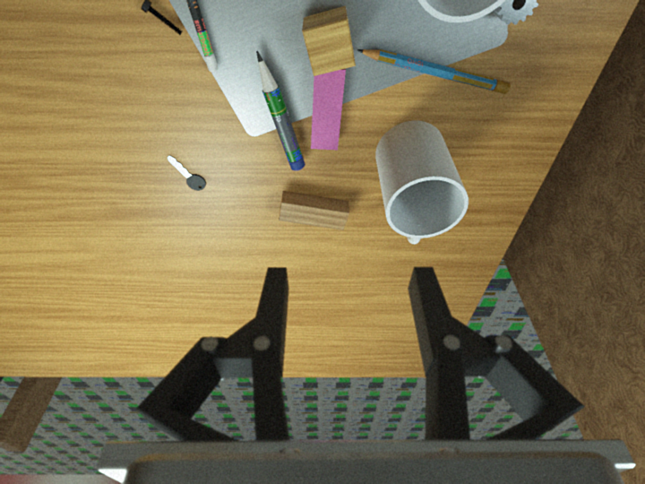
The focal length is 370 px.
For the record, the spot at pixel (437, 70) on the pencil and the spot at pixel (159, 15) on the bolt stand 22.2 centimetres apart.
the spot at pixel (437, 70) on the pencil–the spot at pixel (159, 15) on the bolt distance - 22.2 centimetres
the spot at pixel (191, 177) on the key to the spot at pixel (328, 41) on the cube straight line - 20.4 centimetres
